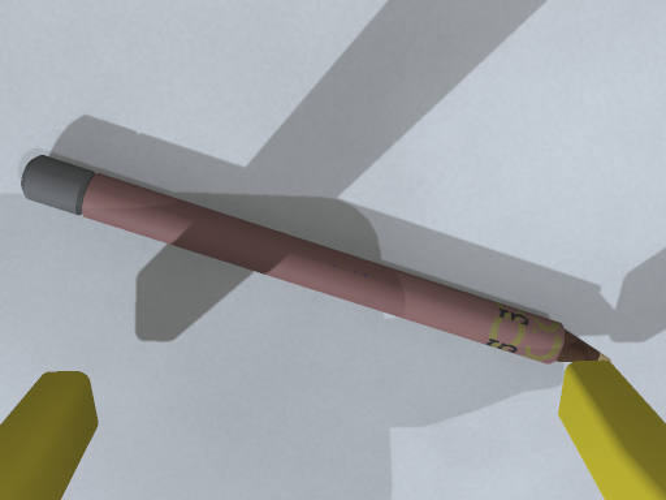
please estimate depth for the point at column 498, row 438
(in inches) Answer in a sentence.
I'd say 4.5 inches.
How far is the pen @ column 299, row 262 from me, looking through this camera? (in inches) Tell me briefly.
Roughly 3.9 inches from the viewpoint.
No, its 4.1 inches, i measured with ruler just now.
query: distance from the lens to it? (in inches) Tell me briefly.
Depth: 4.1 inches.
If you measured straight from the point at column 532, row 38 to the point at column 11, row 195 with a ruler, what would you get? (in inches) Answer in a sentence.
It comes to 3.6 inches.
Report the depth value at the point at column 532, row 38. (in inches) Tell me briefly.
4 inches.
